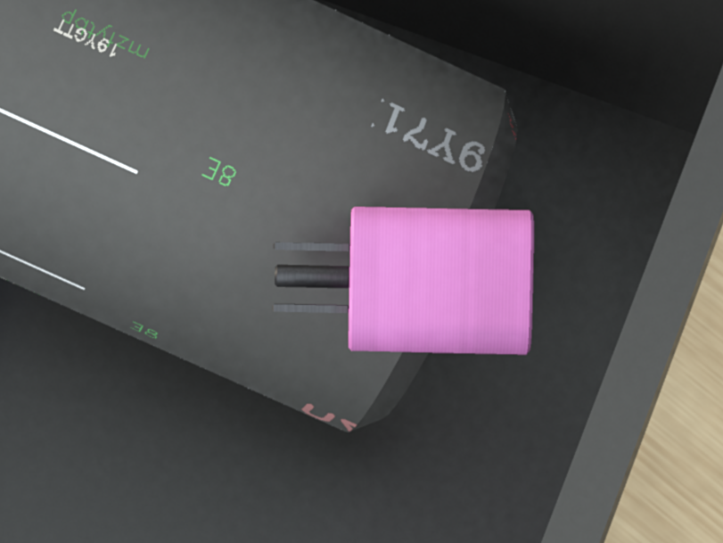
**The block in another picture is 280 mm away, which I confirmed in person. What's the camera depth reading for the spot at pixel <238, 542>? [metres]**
0.63

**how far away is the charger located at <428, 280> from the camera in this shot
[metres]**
0.517

